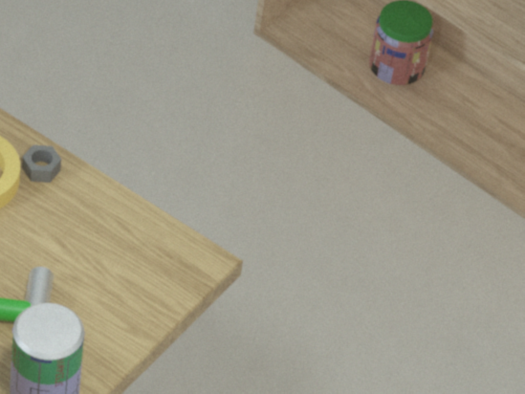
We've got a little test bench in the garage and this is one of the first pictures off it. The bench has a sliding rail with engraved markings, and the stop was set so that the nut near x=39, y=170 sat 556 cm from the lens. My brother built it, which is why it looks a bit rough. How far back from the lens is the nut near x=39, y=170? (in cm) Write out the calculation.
Depth = 556.0 cm (from the question)
Answer: 556.0 cm
